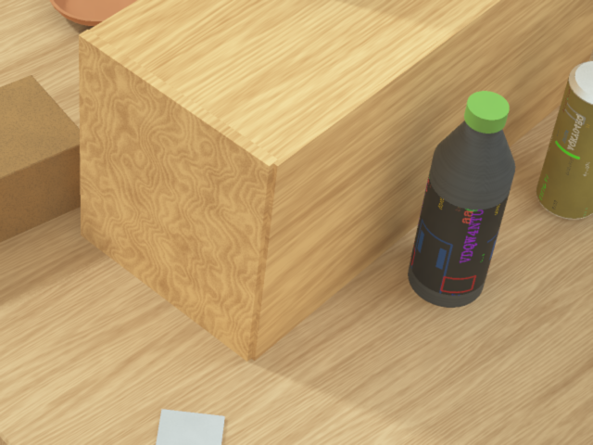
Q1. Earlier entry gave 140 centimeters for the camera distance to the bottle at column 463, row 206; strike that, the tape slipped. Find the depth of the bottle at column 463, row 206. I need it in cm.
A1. 114.6 centimeters

